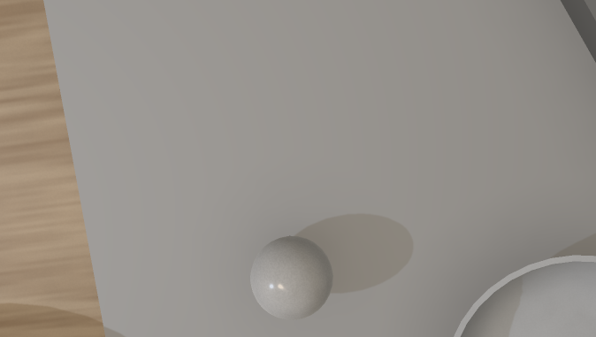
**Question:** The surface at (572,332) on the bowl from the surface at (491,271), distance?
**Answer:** 53 mm

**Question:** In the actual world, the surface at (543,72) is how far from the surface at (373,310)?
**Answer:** 146 mm

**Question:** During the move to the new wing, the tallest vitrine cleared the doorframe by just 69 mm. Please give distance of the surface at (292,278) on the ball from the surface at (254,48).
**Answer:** 111 mm

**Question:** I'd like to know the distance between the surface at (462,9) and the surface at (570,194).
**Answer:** 107 mm

